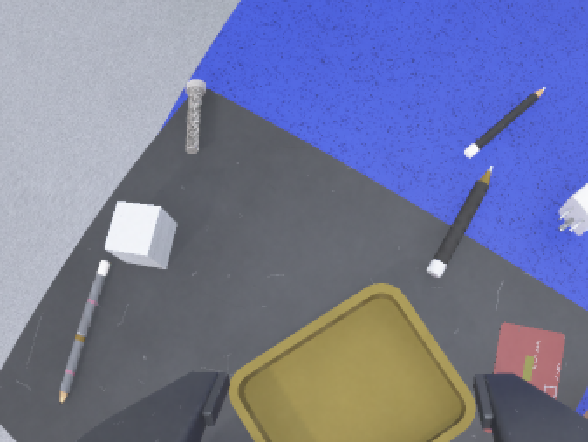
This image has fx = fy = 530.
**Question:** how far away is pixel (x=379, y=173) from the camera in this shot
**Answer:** 43.7 centimeters

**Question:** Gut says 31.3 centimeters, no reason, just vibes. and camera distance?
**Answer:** 43.7 centimeters

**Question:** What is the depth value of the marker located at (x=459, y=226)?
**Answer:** 39.8 centimeters

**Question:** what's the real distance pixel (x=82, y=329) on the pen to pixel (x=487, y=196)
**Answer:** 35.7 centimeters

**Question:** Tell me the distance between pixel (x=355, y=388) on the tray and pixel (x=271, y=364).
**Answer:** 6.6 centimeters

